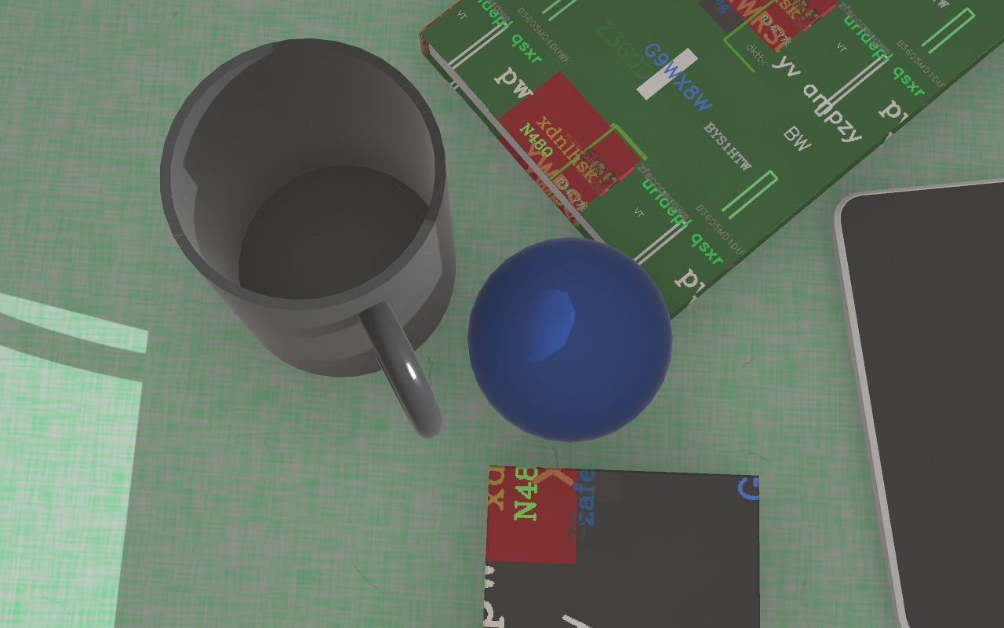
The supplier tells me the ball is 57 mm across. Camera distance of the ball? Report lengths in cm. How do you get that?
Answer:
True span = 5.7 cm (as stated)
Edge pixels: (484, 395), (655, 284)
Apparent span = √((655 - 484)² + (395 - 284)²) = 204 px
Focal length ≈ 1300 px
Distance from the camera = focal length · true span / apparent span = 1300 · 5.7 / 204 = 36.3 cm
